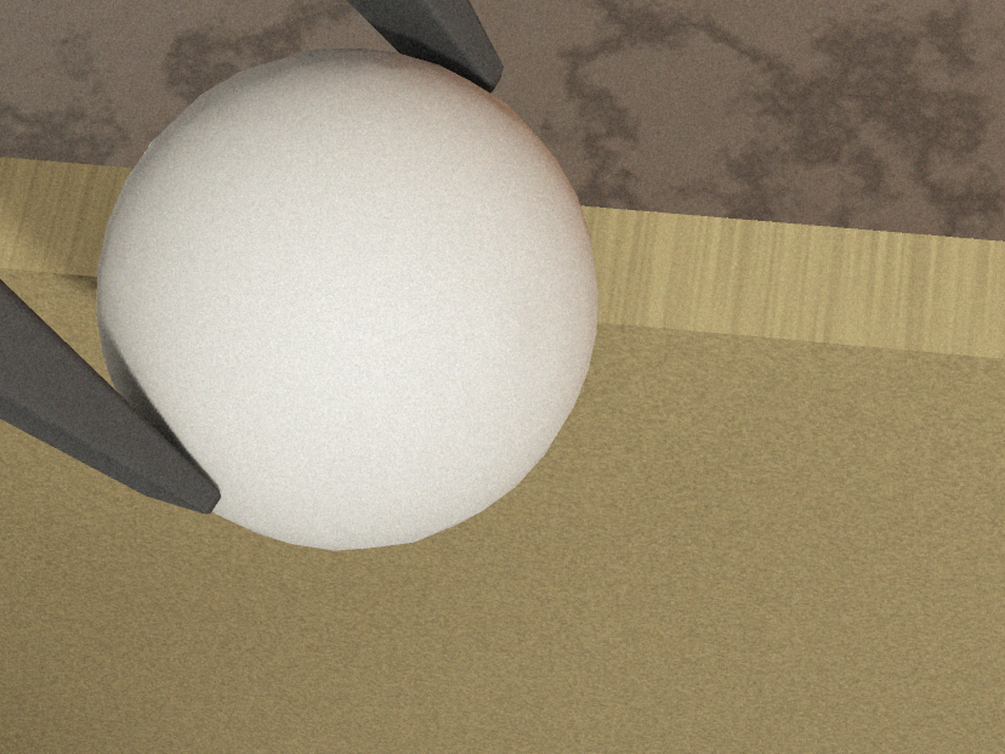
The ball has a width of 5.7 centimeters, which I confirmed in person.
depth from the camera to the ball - 35.9 centimeters
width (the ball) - 5.7 centimeters
